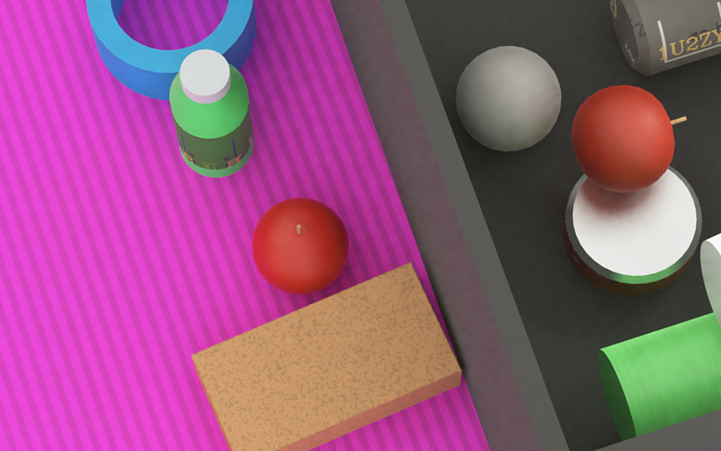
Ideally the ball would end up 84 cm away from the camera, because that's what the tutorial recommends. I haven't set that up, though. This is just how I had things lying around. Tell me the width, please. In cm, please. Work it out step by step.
Distance from the camera ≈ 158.1 cm
Opposite edges: (458, 113), (558, 83)
Apparent size = sqrt((558 - 458)^2 + (113 - 83)^2) = 104 px
Focal length ≈ 2520 px
Physical size = distance from the camera * apparent size / focal length = 158.1 * 104 / 2520 = 6.5 cm
